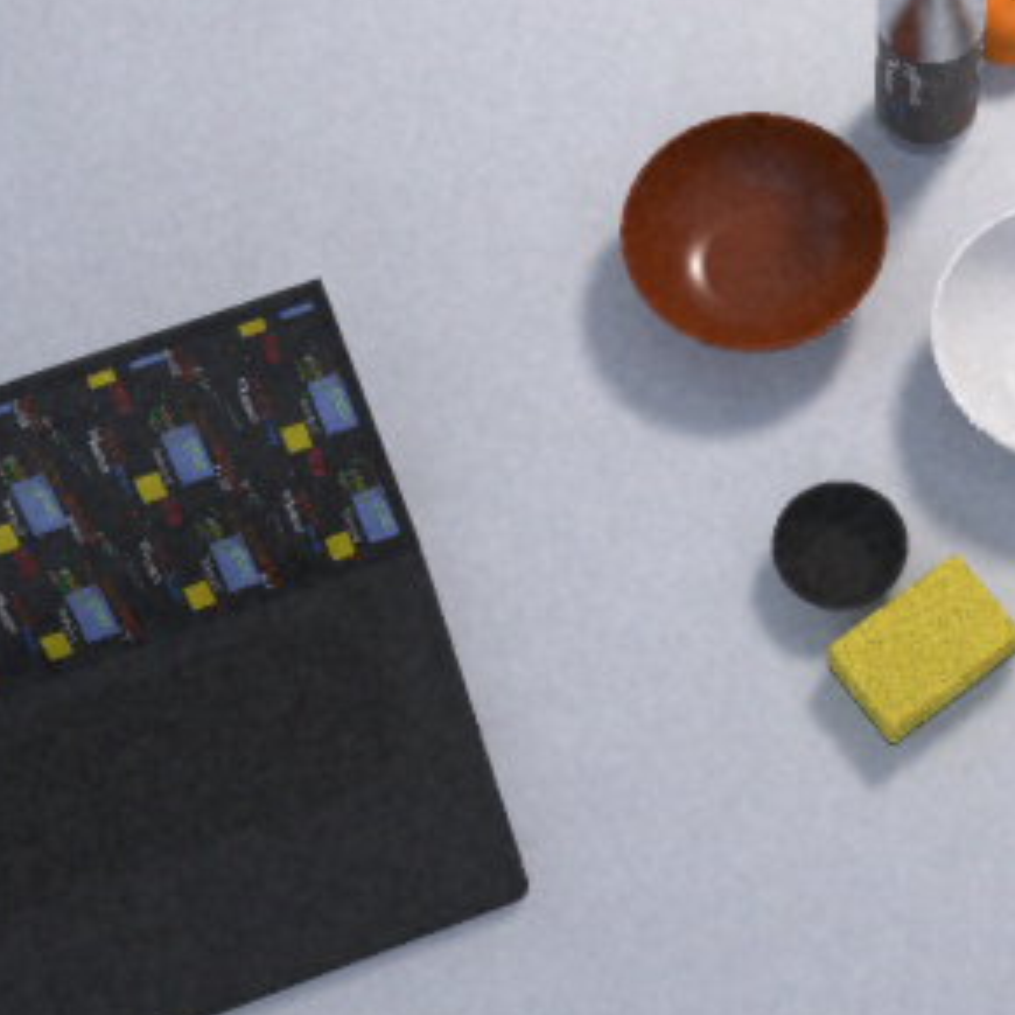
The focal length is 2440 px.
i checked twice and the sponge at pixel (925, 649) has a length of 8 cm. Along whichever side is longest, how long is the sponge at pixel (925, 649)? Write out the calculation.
True size: about 8.0 cm (from the question)
So the length is 8.0 cm.
